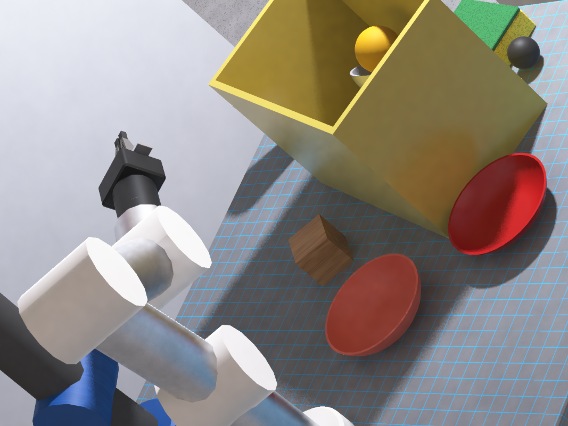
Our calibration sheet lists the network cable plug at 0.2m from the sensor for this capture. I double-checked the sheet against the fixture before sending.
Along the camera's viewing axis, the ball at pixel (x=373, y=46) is 2.9m out.
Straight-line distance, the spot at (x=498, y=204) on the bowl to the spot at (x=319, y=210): 0.3m.
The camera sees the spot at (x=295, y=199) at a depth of 3.1m.
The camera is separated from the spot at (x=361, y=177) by 2.9m.
